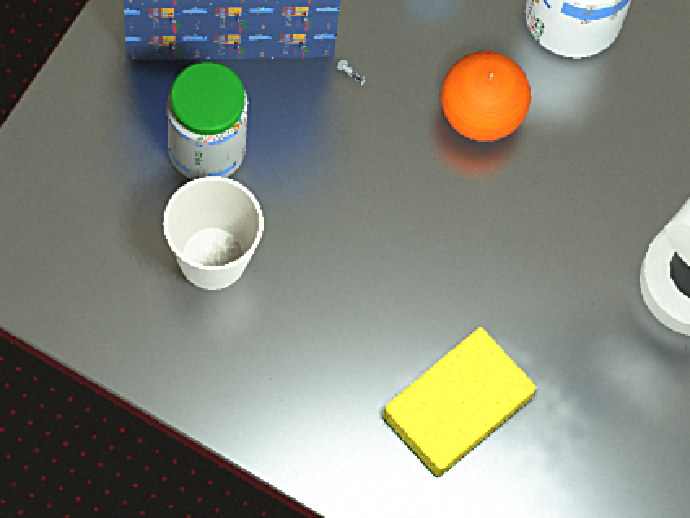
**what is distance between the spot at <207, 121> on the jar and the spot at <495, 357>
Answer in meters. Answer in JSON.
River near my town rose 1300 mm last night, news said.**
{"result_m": 0.32}

